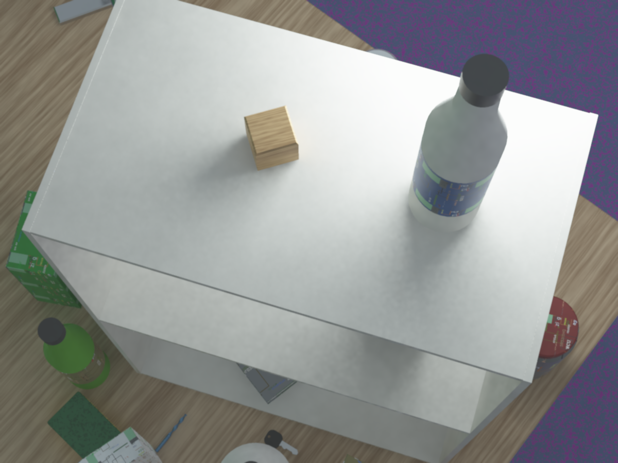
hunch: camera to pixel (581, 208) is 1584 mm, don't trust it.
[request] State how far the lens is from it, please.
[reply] 1576 mm
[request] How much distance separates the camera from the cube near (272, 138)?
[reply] 893 mm
